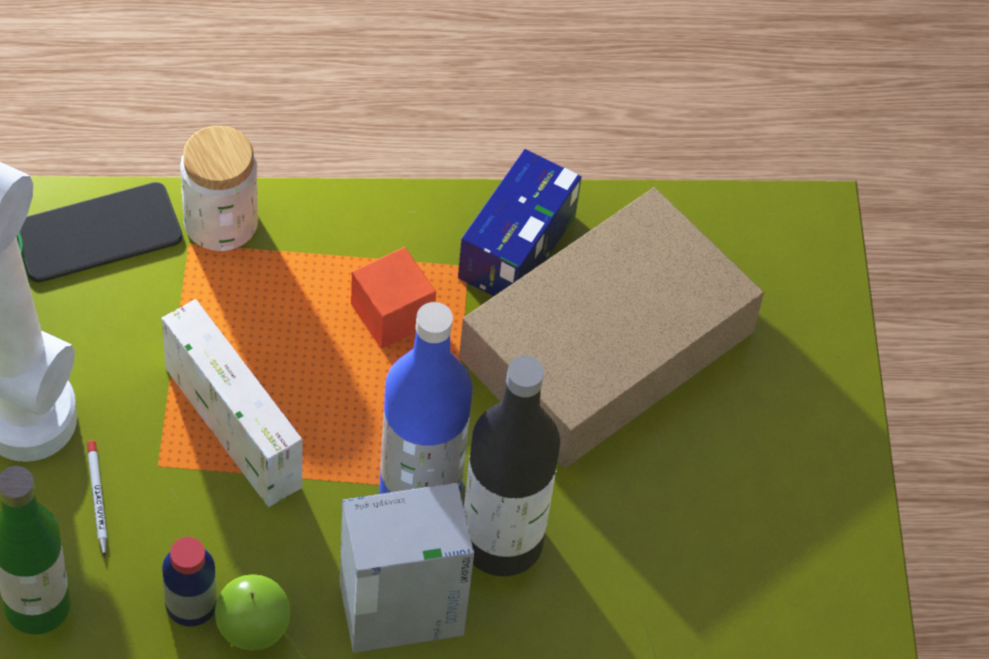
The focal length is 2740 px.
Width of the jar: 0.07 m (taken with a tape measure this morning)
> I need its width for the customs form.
0.07 m
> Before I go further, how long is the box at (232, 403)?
0.2 m
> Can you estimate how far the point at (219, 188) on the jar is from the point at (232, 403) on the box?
0.22 m
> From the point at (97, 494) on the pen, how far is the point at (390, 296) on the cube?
0.33 m
